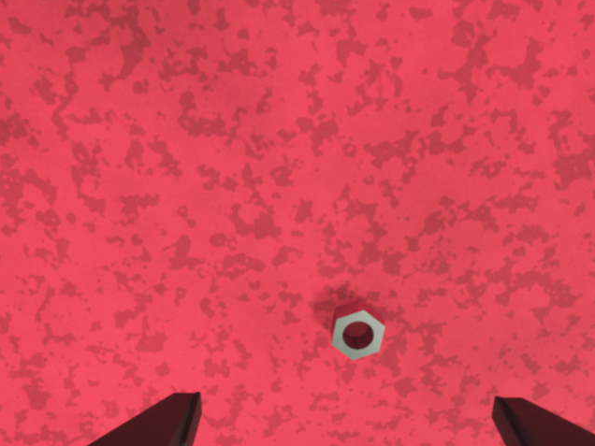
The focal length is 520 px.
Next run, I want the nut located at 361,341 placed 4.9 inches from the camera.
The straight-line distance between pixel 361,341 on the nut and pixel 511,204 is 2.6 inches.
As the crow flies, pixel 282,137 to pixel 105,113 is 2.1 inches.
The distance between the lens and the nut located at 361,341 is 6.9 inches.
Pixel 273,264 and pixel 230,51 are 2.7 inches apart.
